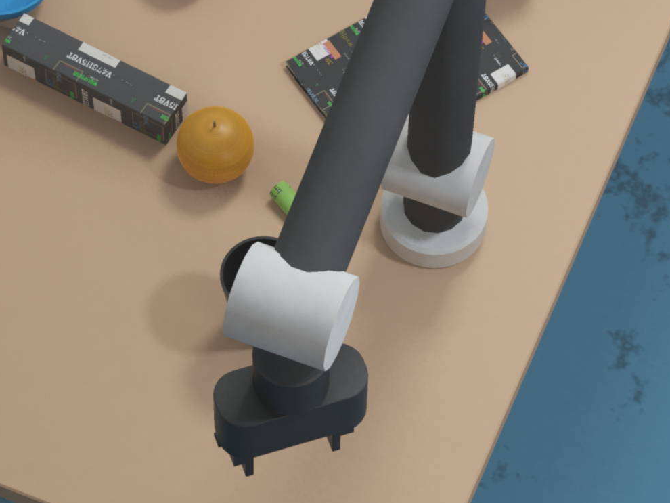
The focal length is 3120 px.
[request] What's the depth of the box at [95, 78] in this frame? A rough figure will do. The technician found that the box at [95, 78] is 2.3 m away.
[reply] 2.3 m
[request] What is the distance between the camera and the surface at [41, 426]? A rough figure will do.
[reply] 2.2 m
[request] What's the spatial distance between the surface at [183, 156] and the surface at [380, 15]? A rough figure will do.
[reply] 0.4 m
